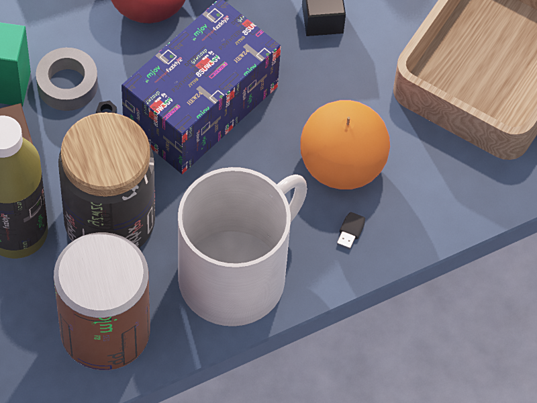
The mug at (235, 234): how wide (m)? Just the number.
0.09

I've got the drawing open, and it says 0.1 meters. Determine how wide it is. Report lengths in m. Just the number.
0.1

